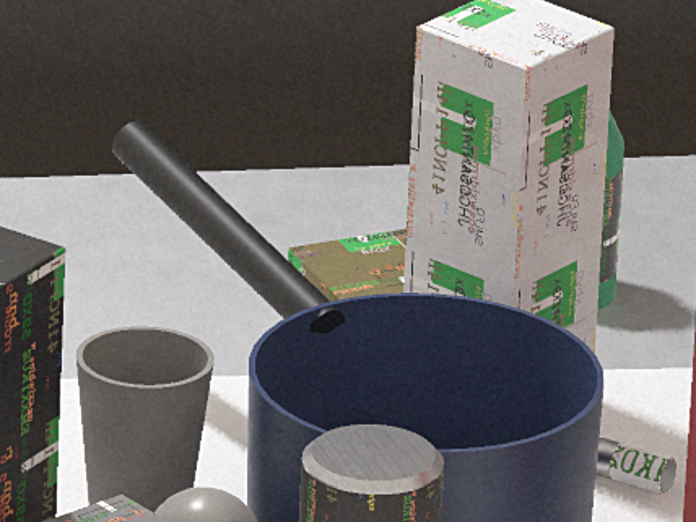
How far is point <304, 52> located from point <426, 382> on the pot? roughly 0.47 m
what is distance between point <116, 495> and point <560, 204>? roughly 0.28 m
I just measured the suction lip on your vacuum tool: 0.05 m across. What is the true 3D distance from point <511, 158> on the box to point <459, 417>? roughly 0.13 m
